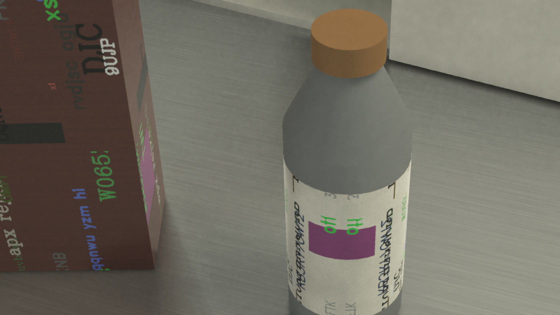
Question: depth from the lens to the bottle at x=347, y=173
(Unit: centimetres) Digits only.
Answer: 40.3

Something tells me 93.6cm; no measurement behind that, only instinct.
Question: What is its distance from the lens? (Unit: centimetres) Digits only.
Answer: 40.3

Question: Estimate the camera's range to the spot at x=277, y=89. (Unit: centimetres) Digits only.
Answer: 62.4

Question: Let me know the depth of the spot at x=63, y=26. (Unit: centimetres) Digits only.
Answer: 41.5

